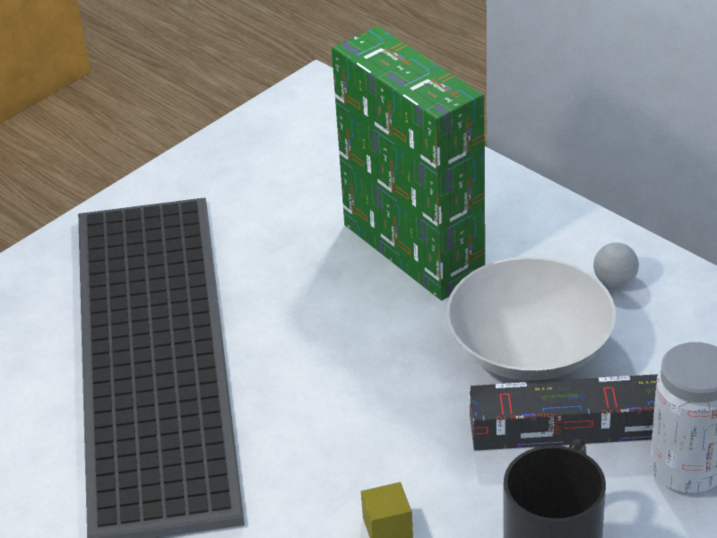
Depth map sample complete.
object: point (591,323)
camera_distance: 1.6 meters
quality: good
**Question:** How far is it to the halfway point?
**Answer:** 0.8 meters

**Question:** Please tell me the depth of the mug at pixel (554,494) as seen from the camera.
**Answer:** 1.4 meters

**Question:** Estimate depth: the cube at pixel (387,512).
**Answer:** 1.4 meters

